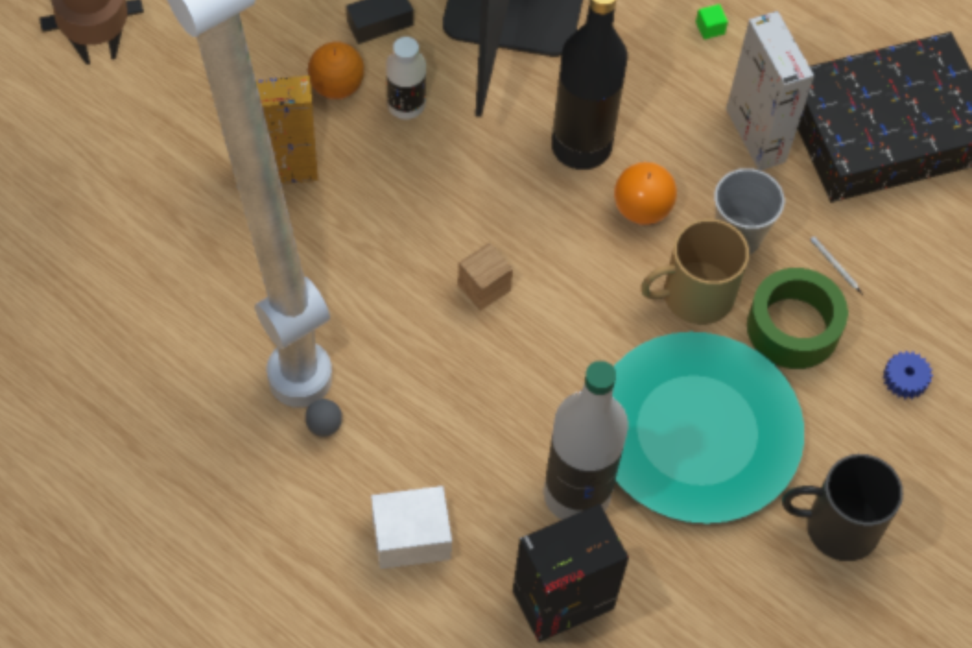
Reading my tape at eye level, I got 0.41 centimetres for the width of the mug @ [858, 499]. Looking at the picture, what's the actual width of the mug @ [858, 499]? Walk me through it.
0.41 centimetres can't be right, so I'll go by the picture.
Distance from the camera ~ 205.7 cm
Opposite edges: (810, 537), (893, 469)
Span in the image = sqrt((893 - 810)**2 + (537 - 469)**2) = 107 px
Focal length ~ 1900 px
Real span = distance from the camera * span in the image / focal length = 205.7 * 107 / 1900 = 11.6 cm
